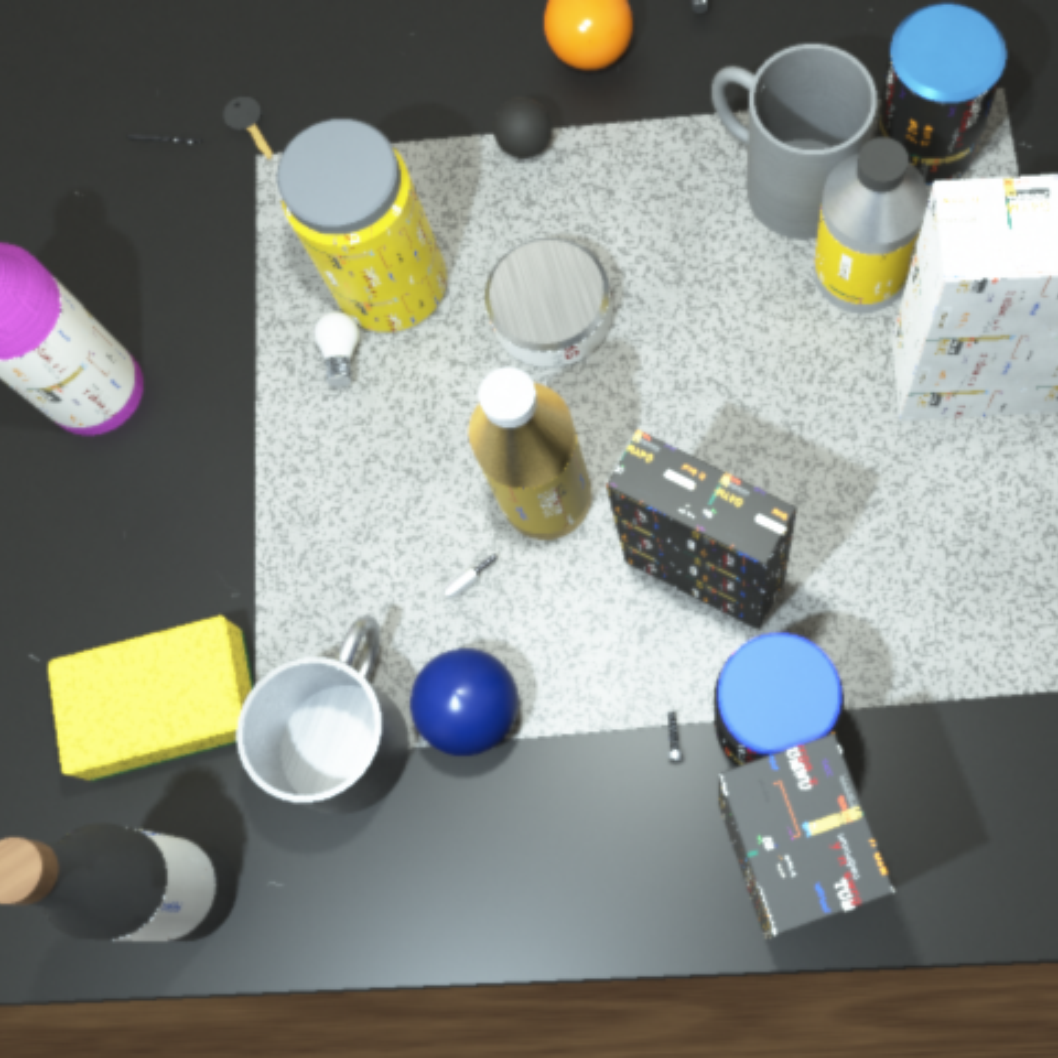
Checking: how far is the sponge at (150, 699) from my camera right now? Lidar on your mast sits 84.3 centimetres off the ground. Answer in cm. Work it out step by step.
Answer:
True size ≈ 11.8 cm
Opposite edges: (57, 724), (249, 674)
Size in pixels = sqrt((249 - 57)^2 + (724 - 674)^2) = 198 px
Focal length ≈ 1410 px
Depth = focal length * true size / size in pixels = 1410 * 11.8 / 198 = 84.0 cm
